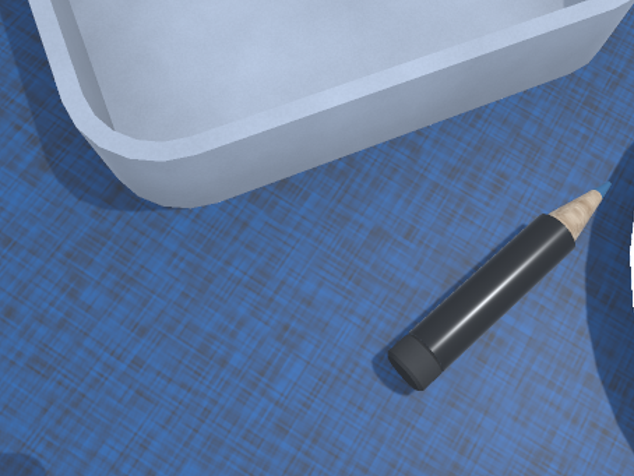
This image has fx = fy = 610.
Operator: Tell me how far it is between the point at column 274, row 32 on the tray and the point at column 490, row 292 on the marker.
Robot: 4.9 in.
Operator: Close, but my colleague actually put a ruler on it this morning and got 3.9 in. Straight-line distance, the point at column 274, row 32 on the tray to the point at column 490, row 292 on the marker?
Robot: 3.9 in.
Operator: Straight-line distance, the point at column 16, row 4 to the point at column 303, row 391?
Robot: 5.6 in.
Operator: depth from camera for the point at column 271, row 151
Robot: 6 in.
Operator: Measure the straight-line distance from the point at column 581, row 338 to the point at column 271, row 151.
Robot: 3.7 in.
